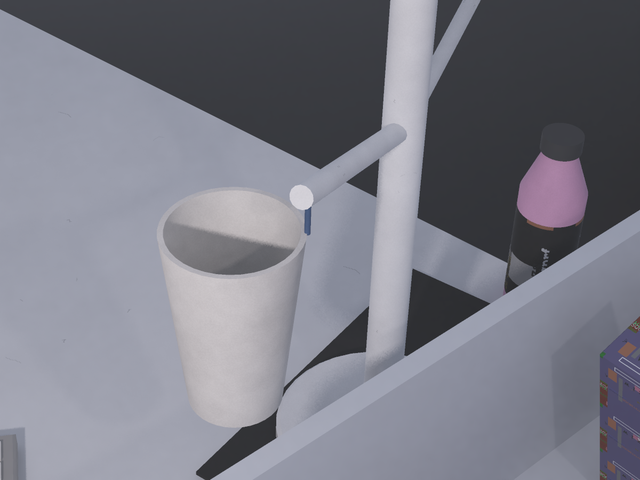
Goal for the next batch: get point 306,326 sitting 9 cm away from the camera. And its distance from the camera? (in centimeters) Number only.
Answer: 97.8
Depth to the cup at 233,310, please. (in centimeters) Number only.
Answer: 61.3
